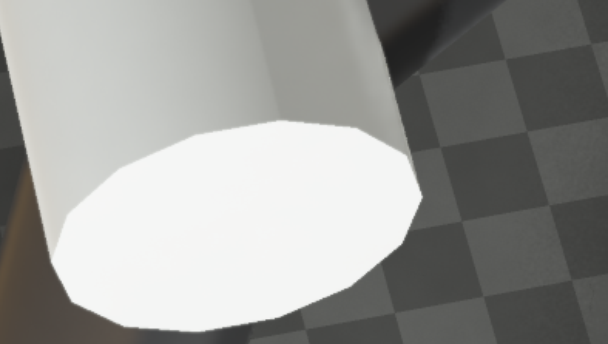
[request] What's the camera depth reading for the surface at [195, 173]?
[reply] 119.8 cm
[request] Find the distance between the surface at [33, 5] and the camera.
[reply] 122.9 cm
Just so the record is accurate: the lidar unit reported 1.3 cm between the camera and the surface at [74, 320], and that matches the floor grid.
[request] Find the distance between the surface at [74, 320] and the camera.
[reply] That 1.3 cm doesn't fit this picture. I'd estimate 128.7 cm.
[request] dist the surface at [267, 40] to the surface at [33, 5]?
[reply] 6.4 cm
